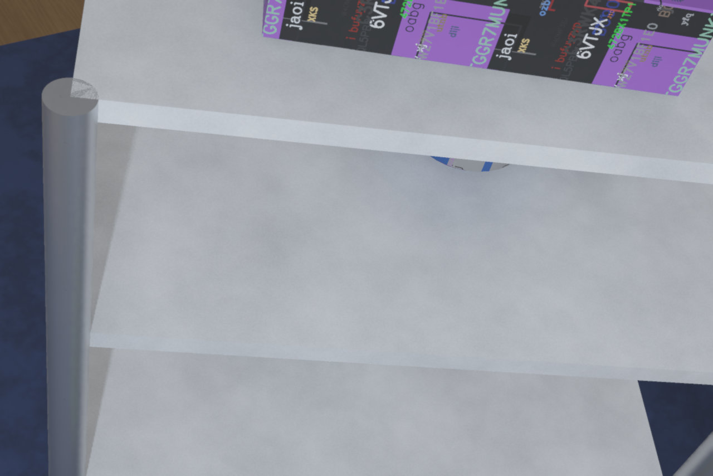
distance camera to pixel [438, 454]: 67 cm.
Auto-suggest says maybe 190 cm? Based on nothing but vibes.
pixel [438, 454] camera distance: 67 cm.
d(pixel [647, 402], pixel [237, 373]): 41.4 cm.
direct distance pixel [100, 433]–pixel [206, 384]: 7.1 cm.
